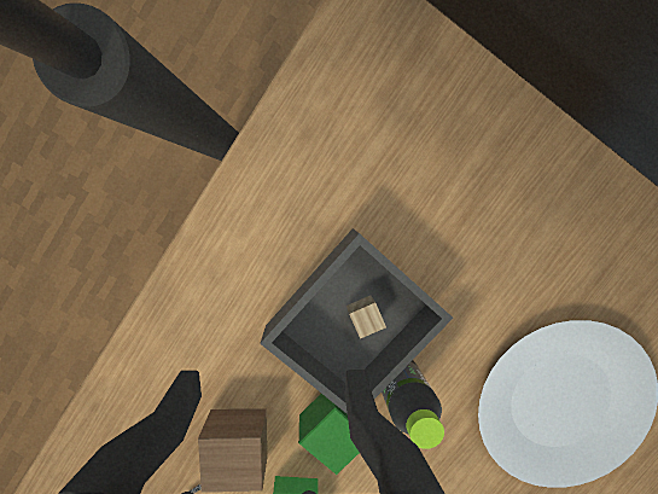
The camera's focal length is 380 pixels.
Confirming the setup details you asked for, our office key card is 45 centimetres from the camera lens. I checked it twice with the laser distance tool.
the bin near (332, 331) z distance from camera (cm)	42
